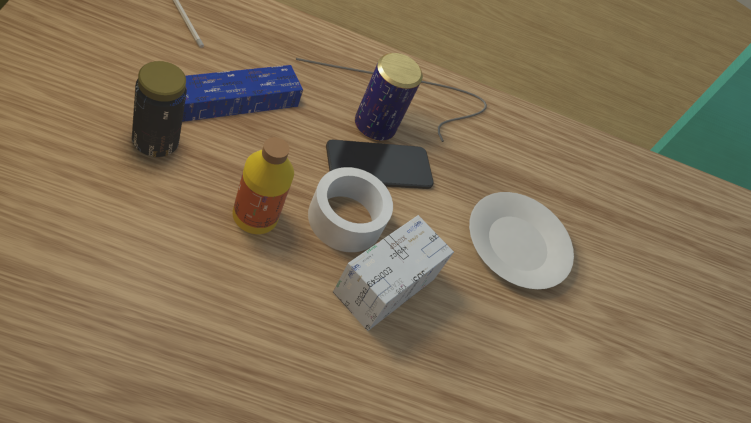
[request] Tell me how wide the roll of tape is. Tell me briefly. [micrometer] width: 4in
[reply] According to the information above, 4in.
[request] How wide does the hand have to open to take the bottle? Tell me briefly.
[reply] 2.3in
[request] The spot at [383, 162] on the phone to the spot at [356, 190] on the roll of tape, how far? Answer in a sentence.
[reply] I get 3.3in.
